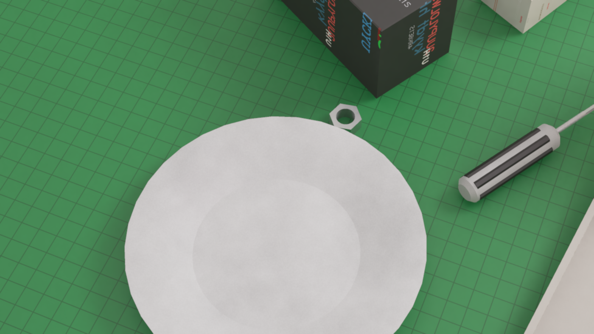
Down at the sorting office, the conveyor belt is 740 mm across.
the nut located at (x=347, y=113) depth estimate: 704 mm
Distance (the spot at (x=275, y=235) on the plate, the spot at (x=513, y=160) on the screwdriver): 160 mm
